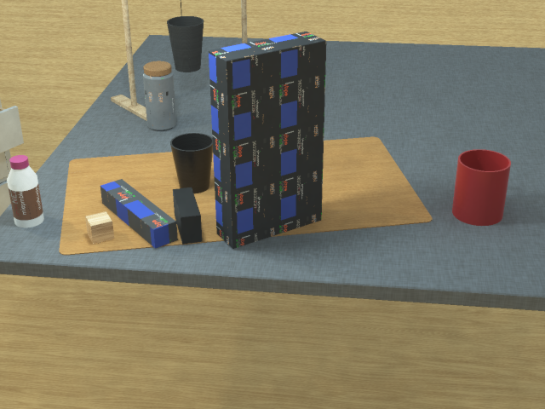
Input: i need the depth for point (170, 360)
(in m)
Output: 2.23 m
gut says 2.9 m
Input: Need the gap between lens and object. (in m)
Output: 2.23 m
